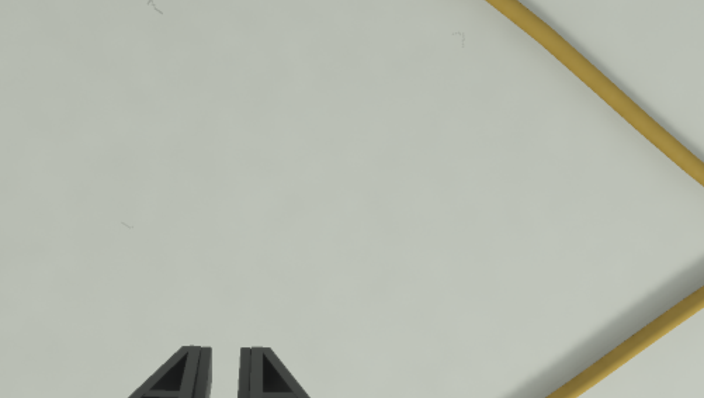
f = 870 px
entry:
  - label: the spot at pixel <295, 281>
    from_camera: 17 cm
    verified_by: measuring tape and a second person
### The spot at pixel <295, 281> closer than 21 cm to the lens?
yes

